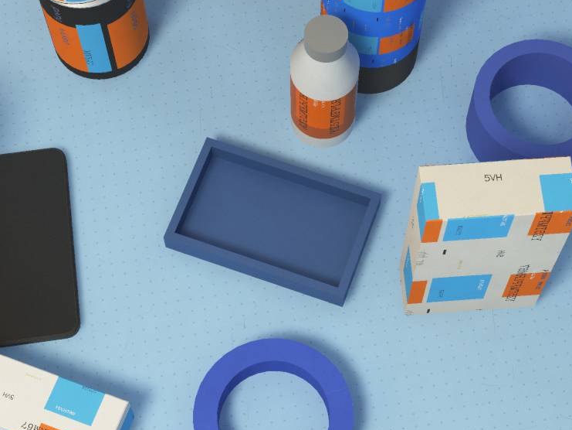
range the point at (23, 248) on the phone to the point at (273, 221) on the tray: 0.18m
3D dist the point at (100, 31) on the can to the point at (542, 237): 0.35m
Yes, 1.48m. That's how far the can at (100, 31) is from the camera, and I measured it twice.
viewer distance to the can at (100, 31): 1.48m
